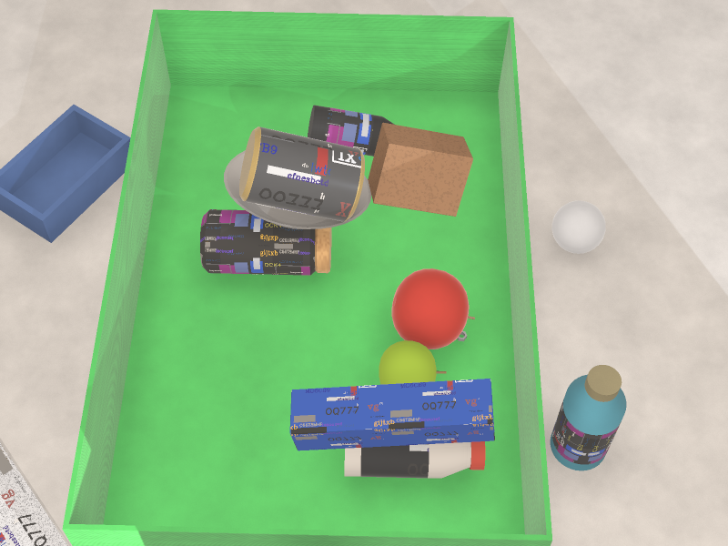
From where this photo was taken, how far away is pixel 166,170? 126.8 cm
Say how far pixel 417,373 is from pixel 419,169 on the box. 20.8 cm
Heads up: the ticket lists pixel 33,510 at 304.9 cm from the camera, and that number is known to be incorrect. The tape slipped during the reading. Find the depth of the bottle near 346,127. 119.1 cm
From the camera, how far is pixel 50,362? 113.5 cm
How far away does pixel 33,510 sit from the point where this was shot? 187.2 cm
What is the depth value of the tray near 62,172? 126.5 cm
